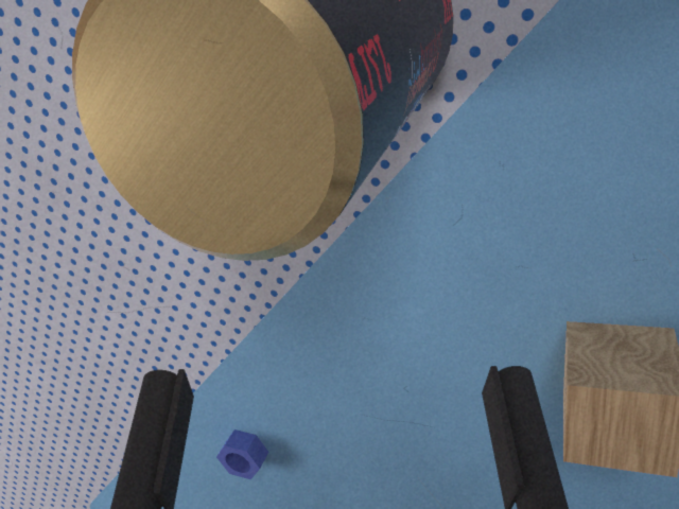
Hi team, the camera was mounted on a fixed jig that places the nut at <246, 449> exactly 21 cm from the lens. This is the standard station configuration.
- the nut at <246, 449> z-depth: 21 cm
